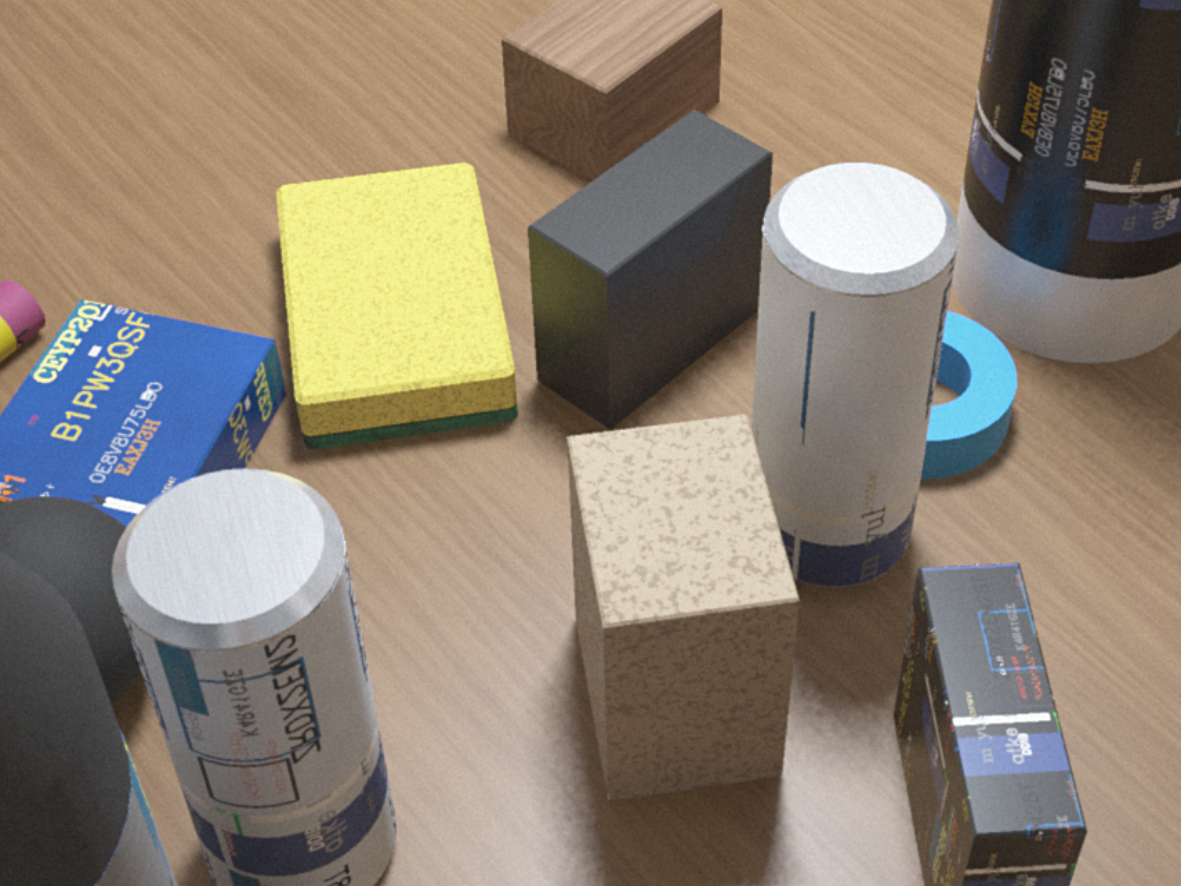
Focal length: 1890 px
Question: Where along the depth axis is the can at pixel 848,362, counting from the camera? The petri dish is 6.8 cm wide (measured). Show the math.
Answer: True size ≈ 5.1 cm
Edge pixels: (756, 369), (935, 380)
Apparent size = √((935 - 756)² + (380 - 369)²) = 179 px
Distance from the camera = focal length × true size / apparent size = 1890 × 5.1 / 179 = 53.8 cm
